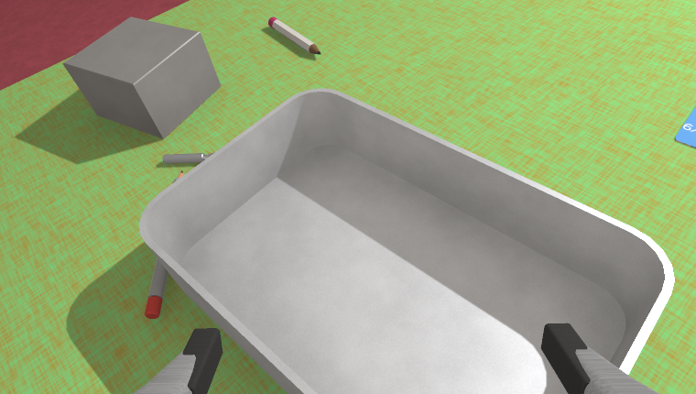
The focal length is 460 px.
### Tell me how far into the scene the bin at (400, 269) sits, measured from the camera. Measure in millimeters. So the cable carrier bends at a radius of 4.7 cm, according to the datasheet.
273 mm

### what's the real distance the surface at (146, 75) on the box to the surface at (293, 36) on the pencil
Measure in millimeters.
154 mm

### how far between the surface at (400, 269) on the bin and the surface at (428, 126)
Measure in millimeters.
131 mm

